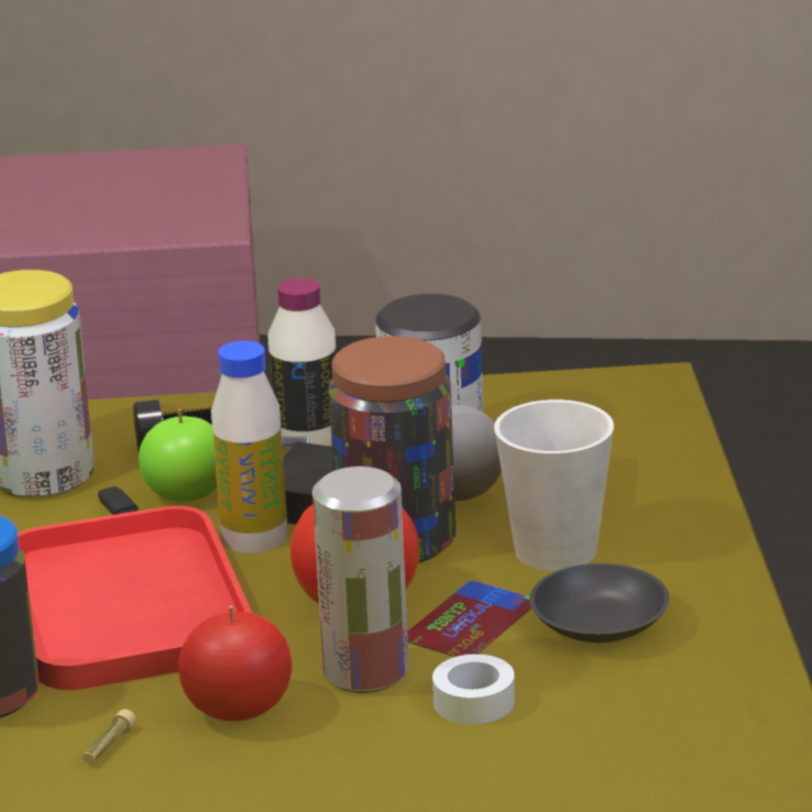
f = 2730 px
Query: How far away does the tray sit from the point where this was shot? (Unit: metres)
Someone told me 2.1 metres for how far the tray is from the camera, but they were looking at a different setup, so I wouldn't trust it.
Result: About 1.79 m.
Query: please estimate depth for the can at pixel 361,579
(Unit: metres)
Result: About 1.65 m.
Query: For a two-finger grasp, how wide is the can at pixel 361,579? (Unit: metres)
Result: About 0.05 m.
